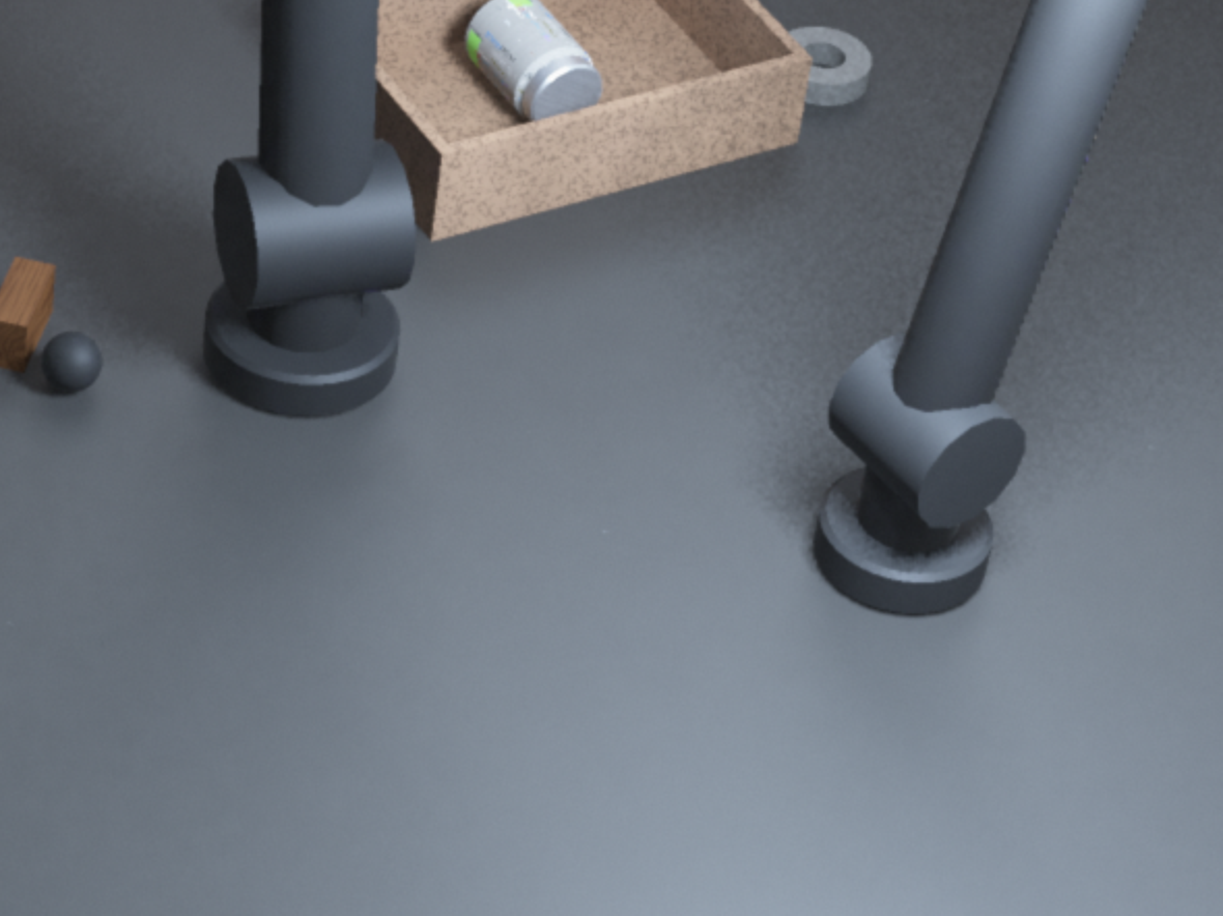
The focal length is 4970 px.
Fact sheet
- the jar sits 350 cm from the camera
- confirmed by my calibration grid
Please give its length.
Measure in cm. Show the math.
Depth = 350.0 cm (given)
Endpoints: (484, 6), (575, 108)
Span in pixels = √((575 - 484)² + (108 - 6)²) = 137 px
True span = depth × span in pixels / focal length = 350.0 × 137 / 4970 = 9.6 cm
